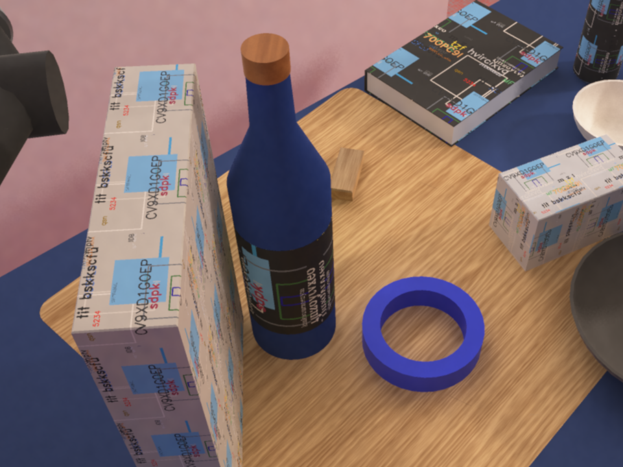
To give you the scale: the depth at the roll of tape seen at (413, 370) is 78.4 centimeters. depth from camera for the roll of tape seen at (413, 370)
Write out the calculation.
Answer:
Distance from the camera: about 78.4 cm (from the question)
Answer: 78.4 cm
